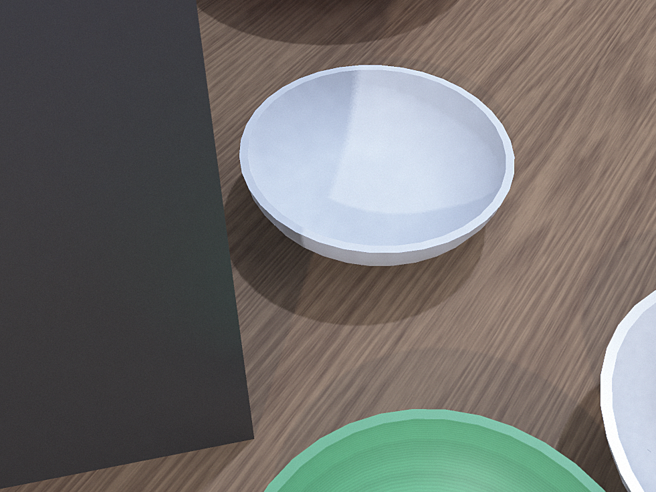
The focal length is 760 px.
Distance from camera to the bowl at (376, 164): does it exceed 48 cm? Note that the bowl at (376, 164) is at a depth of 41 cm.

no

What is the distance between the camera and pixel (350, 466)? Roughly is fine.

28 cm

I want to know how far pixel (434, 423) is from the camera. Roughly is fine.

28 cm

